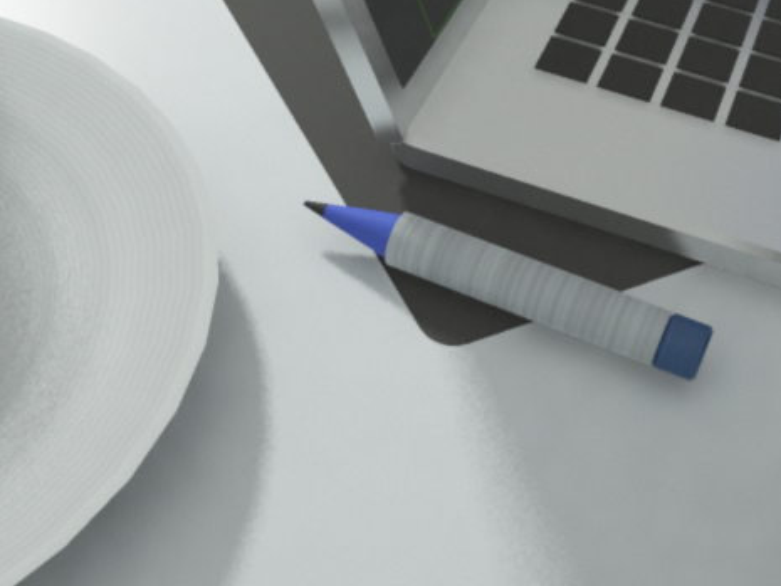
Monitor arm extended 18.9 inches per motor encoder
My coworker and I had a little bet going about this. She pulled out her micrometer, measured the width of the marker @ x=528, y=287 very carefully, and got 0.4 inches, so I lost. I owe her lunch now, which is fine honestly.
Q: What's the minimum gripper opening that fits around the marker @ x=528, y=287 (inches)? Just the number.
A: 0.4
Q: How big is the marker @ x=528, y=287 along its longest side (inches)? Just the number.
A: 3.2
